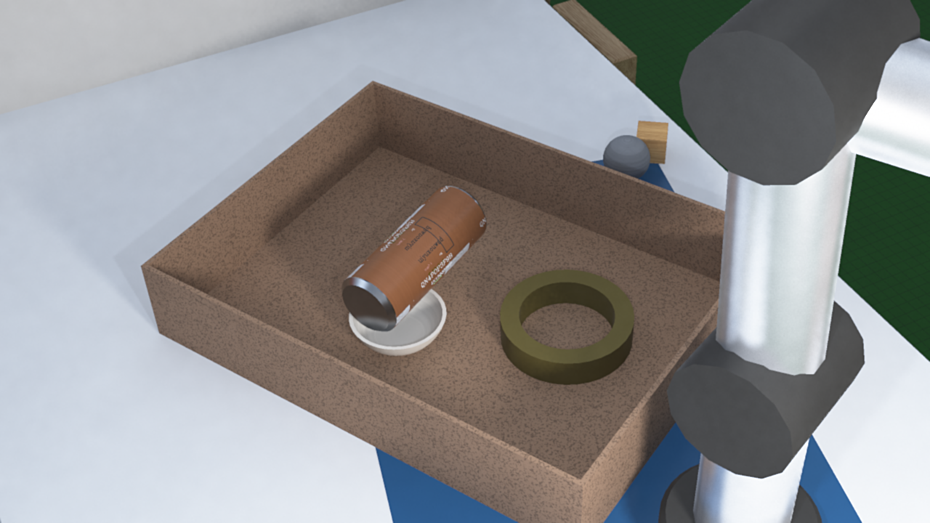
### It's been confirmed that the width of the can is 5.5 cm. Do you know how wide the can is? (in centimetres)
5.5 cm

